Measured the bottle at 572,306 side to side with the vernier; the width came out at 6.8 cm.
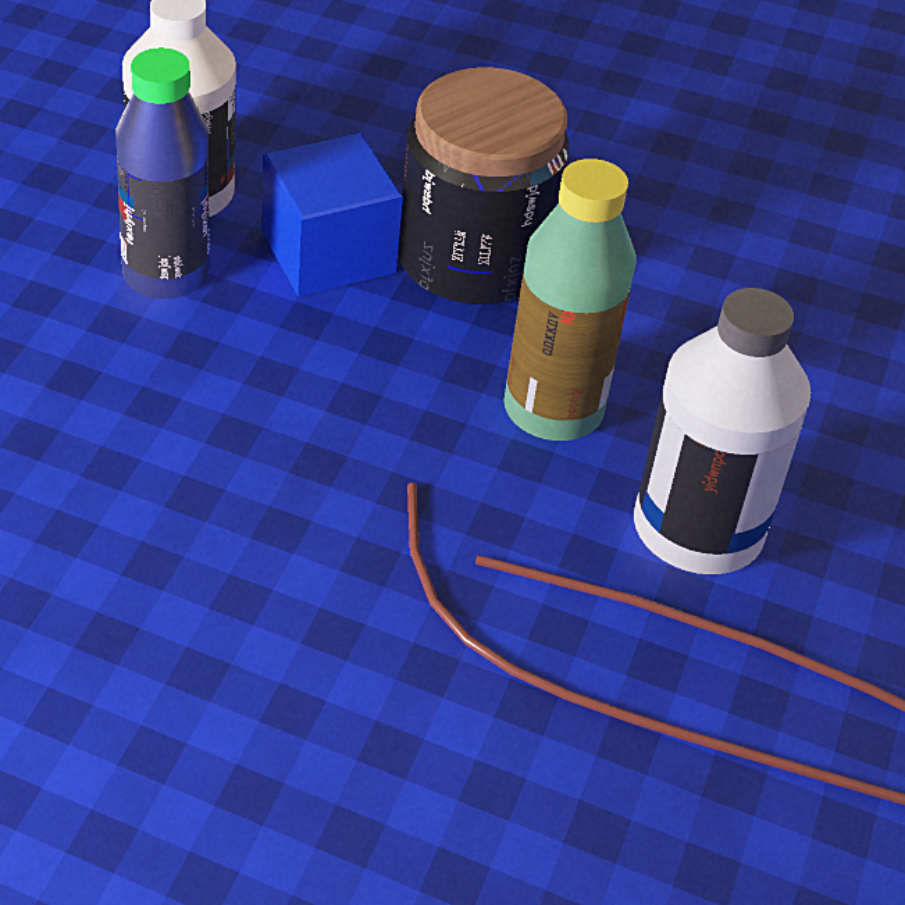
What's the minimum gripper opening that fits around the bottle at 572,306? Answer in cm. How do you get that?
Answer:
True size ≈ 6.8 cm (from the question)
Answer: 6.8 cm
